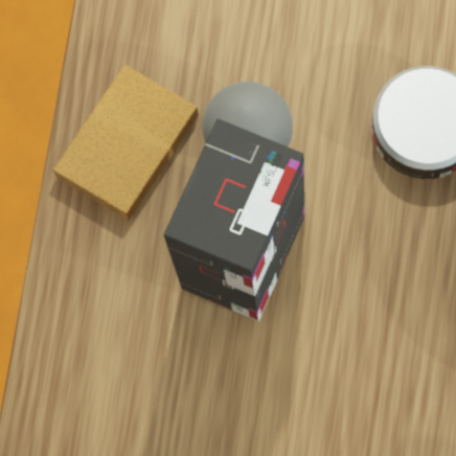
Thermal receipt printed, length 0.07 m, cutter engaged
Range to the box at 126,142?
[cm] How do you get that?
Actual size ≈ 7.0 cm
Edge pixels: (89, 117), (163, 166)
Size in pixels = √((163 - 89)² + (166 - 117)²) = 89 px
Focal length ≈ 1700 px
Depth = focal length · actual size / size in pixels = 1700 · 7.0 / 89 = 133.7 cm
